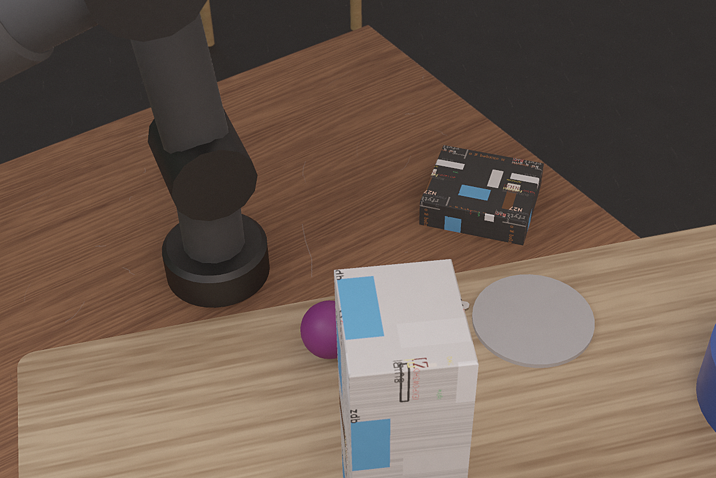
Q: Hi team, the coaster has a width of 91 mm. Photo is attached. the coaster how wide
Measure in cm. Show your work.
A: Physical size = 9.1 cm (your figure)
Answer: 9.1 cm
